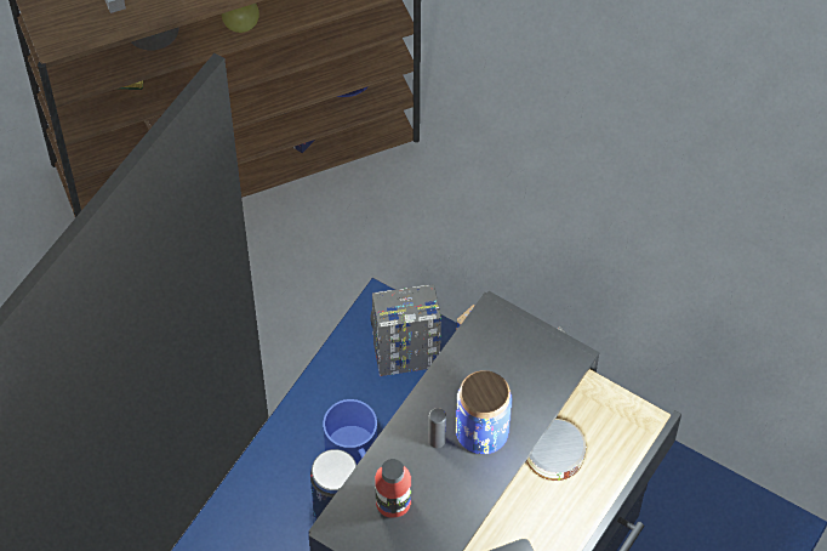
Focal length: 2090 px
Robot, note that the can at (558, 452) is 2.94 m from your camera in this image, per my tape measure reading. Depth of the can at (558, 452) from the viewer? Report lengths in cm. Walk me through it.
Distance ~ 294.0 cm (from the question)
Answer: 294.0 cm
